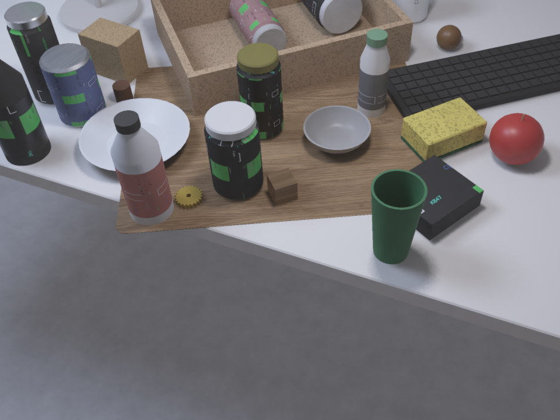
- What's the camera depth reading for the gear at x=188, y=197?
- roughly 89 cm
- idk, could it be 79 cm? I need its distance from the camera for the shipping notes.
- roughly 89 cm
